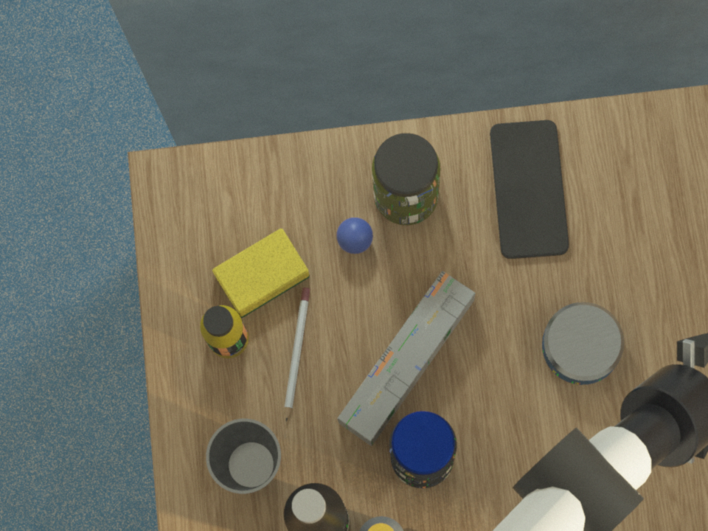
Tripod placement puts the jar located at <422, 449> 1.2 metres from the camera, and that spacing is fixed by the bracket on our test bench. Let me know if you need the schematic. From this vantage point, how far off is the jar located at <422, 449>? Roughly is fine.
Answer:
1.2 metres
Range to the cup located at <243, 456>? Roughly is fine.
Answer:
1.3 metres
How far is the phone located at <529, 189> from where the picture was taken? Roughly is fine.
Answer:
1.3 metres
